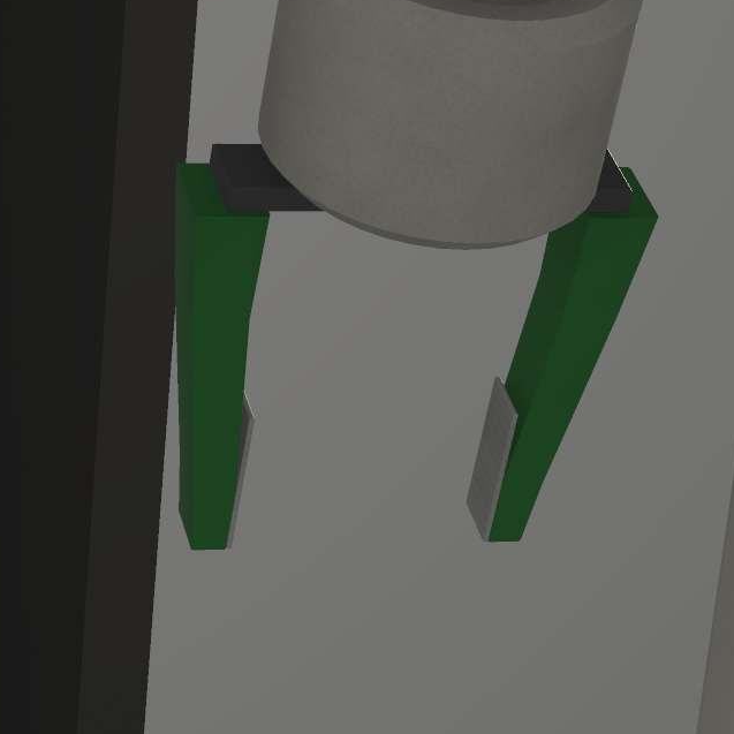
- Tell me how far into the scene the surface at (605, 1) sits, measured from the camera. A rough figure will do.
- Approx. 61 centimeters
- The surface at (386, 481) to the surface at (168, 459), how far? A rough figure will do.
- Approx. 24 centimeters
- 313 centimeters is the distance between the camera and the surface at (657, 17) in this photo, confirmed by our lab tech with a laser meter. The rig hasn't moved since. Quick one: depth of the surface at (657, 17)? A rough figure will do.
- 313 centimeters
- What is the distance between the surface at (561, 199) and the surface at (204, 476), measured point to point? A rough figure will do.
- Approx. 11 centimeters
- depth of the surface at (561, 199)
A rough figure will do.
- Approx. 63 centimeters
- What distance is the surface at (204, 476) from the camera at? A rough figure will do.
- Approx. 68 centimeters
